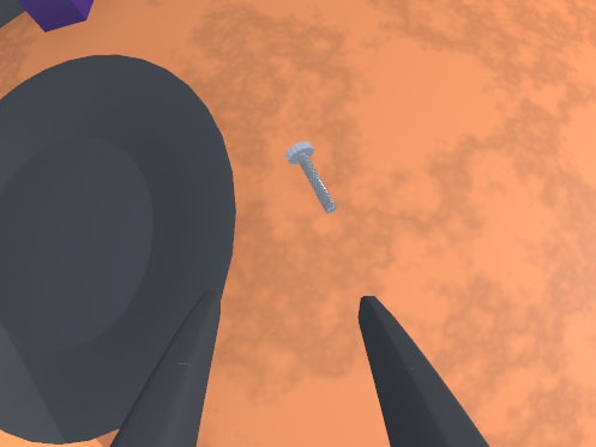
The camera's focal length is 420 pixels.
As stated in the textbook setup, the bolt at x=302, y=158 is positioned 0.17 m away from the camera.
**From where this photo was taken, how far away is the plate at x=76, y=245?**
About 0.174 m

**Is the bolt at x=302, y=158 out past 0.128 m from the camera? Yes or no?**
Yes

